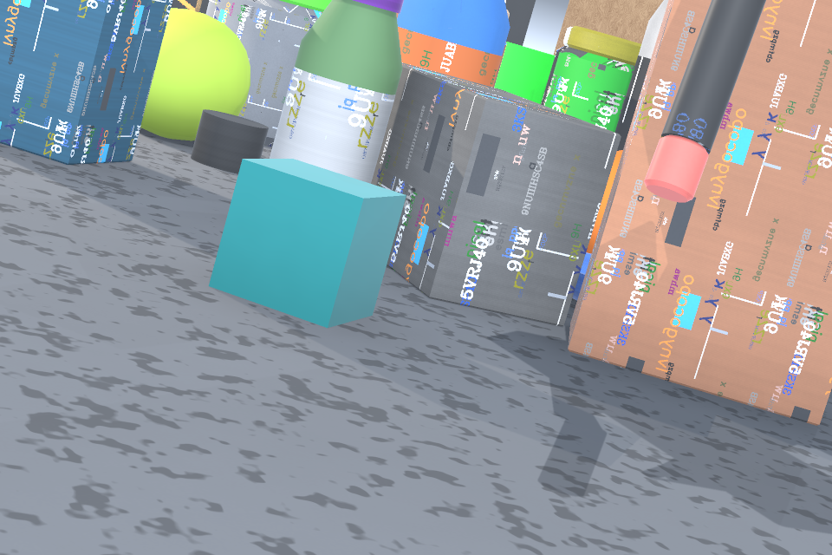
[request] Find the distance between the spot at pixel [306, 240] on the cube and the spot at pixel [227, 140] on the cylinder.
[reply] Roughly 31.3 cm
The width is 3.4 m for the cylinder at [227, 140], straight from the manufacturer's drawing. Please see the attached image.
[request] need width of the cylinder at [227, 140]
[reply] About 3.4 cm, going by the photo. Is 3.4 m a typo?
